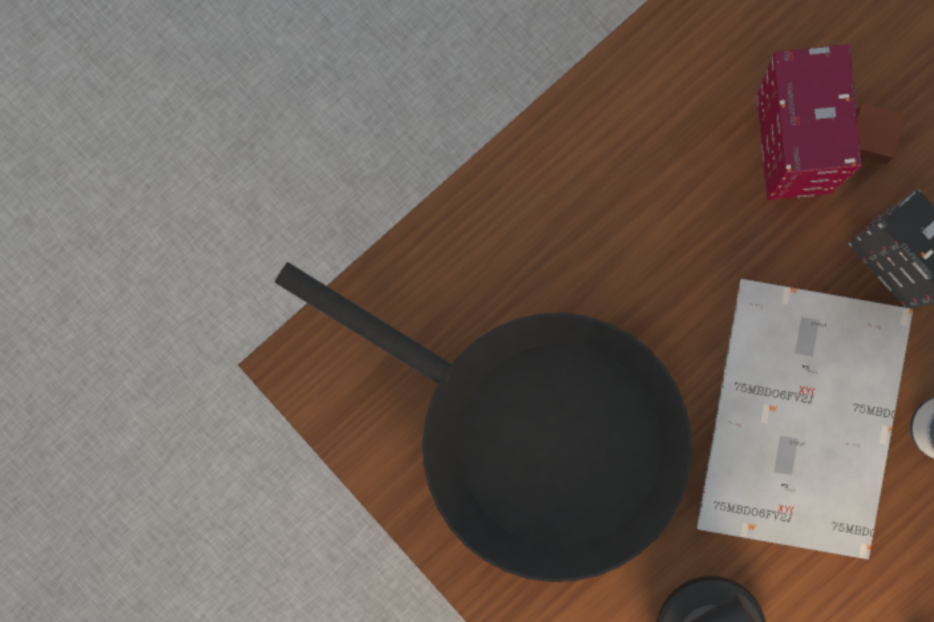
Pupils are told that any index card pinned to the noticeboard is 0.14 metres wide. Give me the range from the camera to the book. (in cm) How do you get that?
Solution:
Physical size ~ 15.8 cm
Edge pixels: (719, 404), (891, 434)
Size in pixels = sqrt((891 - 719)**2 + (434 - 404)**2) = 175 px
Focal length ~ 1350 px
Depth = focal length * physical size / size in pixels = 1350 * 15.8 / 175 = 121.9 cm
